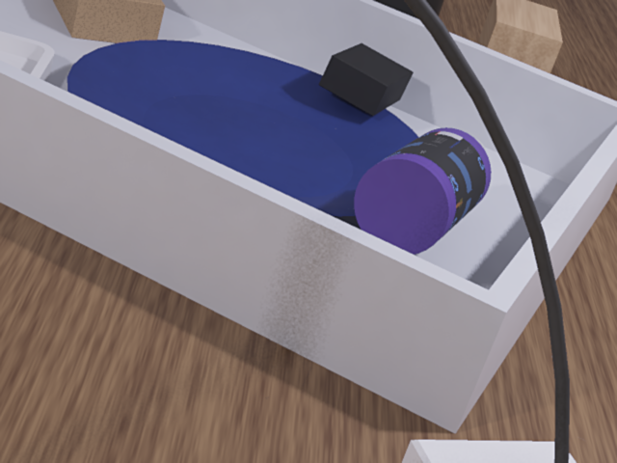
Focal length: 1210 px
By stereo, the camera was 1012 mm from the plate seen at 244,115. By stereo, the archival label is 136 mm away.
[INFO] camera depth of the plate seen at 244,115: 1012 mm.
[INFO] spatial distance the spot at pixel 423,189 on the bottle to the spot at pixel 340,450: 201 mm.
